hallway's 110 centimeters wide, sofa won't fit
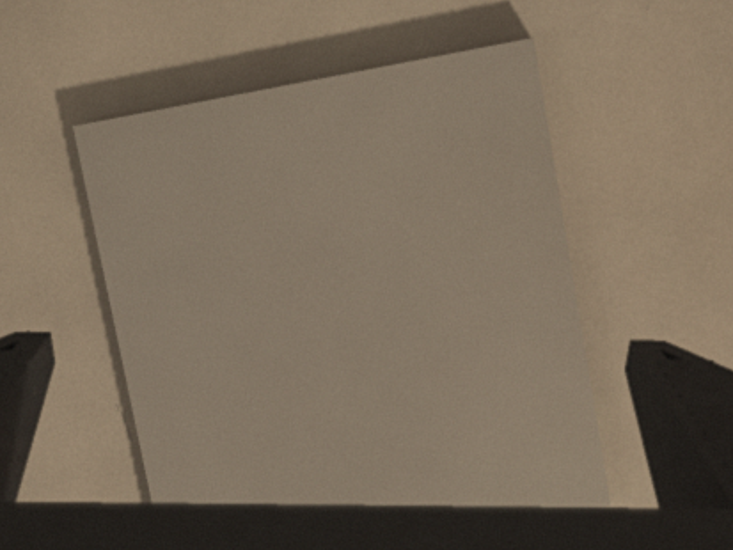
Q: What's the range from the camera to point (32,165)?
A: about 20.9 centimeters
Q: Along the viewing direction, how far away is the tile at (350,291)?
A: about 20.1 centimeters
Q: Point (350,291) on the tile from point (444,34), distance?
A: about 5.2 centimeters
